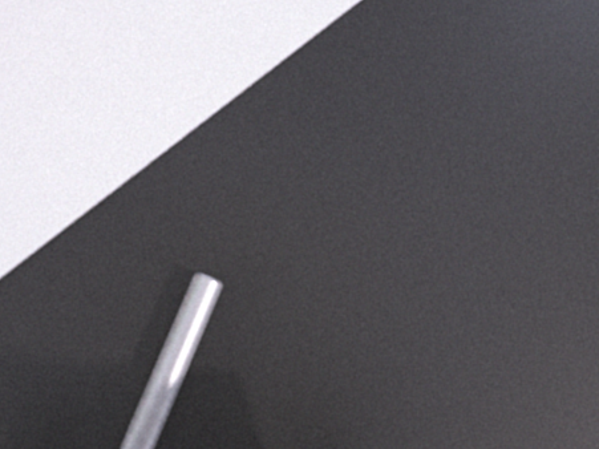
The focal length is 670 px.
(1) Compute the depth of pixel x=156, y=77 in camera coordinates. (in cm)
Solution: 11.7cm
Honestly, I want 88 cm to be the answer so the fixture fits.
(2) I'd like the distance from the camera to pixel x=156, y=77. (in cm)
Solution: 11.7cm
